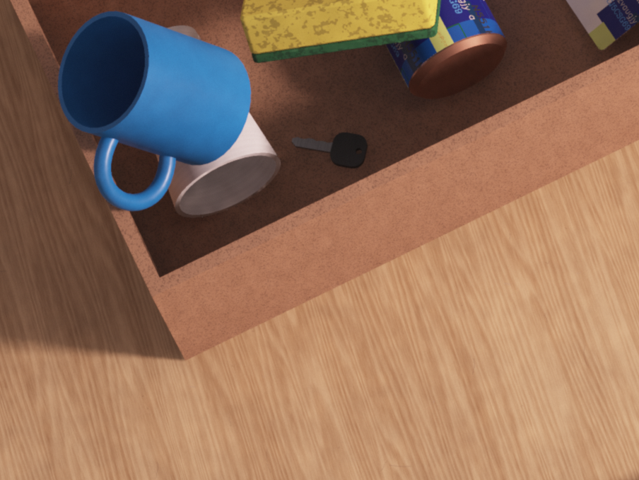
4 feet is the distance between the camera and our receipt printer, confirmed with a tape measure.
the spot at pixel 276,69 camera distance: 6 feet
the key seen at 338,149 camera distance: 6 feet
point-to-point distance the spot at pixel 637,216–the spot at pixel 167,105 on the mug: 1 foot
